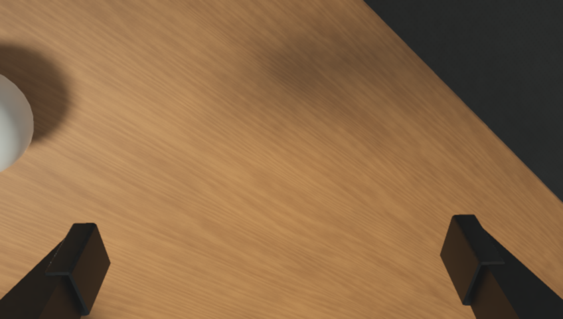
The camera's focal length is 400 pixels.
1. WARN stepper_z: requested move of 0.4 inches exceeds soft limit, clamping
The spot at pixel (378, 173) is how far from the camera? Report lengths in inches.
12.5 inches
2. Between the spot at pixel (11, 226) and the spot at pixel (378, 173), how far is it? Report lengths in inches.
10.1 inches
